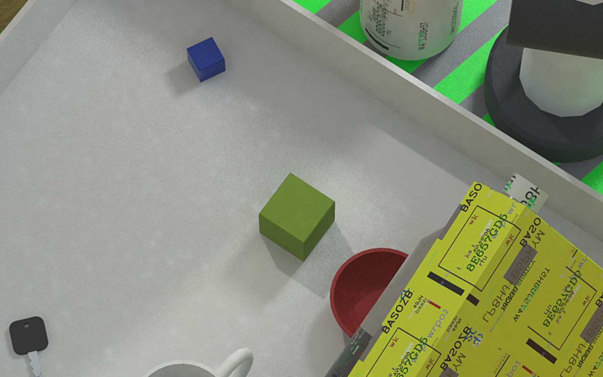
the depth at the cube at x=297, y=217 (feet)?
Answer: 6
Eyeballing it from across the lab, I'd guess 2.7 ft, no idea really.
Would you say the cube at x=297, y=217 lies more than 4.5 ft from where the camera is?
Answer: yes
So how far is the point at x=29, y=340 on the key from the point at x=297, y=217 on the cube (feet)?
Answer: 0.7
